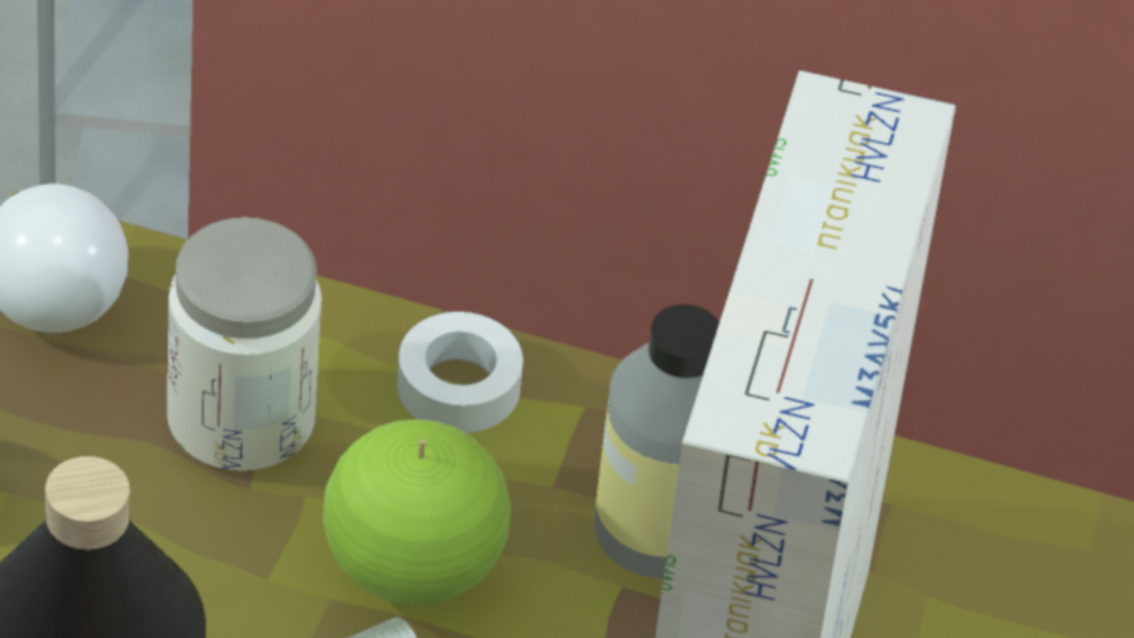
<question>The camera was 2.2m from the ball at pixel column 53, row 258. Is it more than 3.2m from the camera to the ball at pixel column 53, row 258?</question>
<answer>no</answer>
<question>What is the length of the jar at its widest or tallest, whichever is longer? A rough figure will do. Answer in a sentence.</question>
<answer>Along its longest axis, the jar measures 0.1m.</answer>
